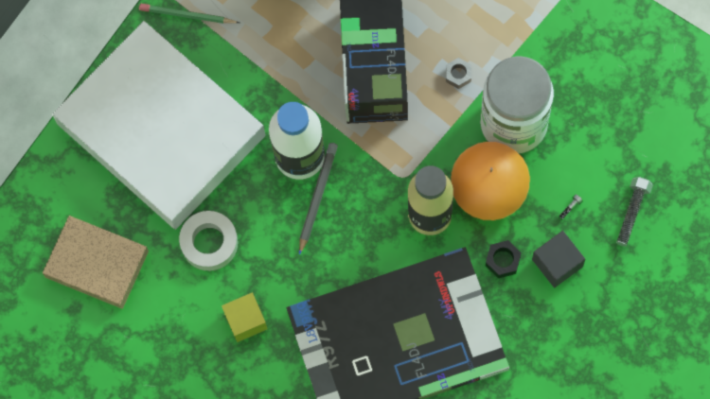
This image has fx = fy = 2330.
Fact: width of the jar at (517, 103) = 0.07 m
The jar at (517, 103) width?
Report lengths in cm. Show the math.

Physical size: about 7.0 cm (given)
No estimate is needed, so the answer is 7.0 cm.
